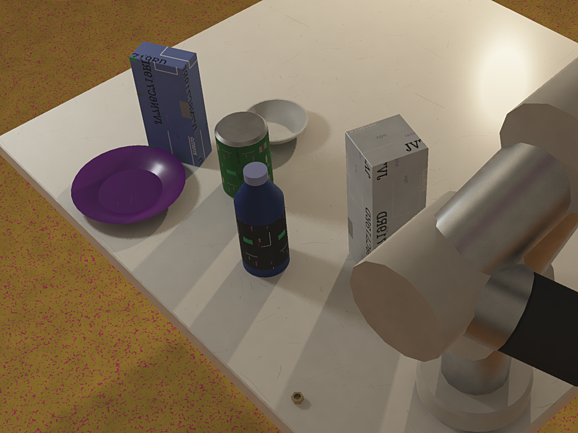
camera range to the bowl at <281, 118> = 150.5 cm
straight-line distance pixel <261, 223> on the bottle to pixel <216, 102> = 40.2 cm
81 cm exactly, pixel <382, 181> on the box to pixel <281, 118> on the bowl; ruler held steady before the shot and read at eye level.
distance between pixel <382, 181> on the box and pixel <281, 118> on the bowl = 81 cm
